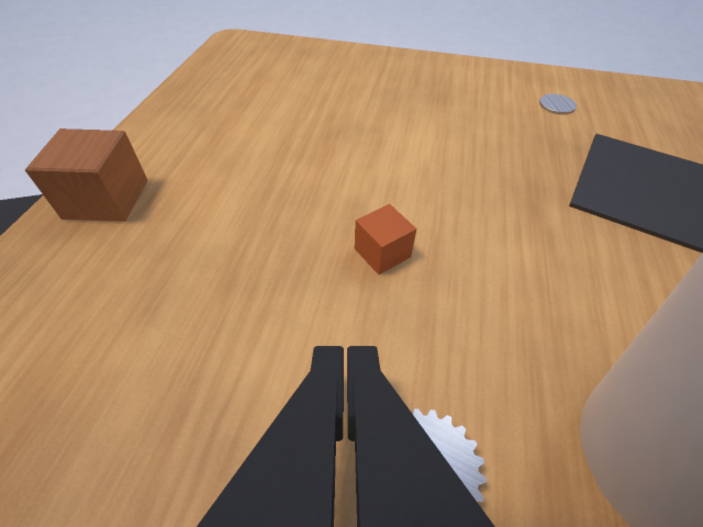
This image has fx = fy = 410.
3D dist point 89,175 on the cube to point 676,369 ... 19.5 cm
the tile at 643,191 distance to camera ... 19.8 cm
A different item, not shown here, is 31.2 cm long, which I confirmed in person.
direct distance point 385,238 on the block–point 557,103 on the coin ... 17.2 cm
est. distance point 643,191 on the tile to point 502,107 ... 9.4 cm
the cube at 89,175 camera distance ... 16.1 cm
